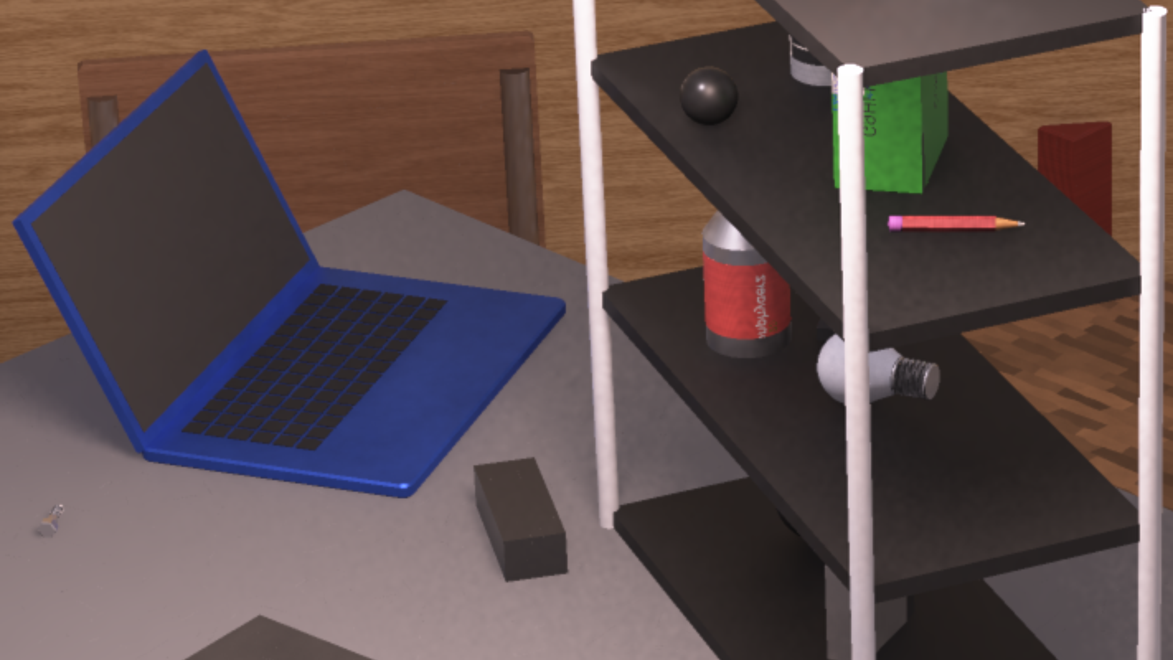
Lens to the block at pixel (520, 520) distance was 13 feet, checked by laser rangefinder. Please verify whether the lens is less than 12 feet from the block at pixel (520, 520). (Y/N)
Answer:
N.
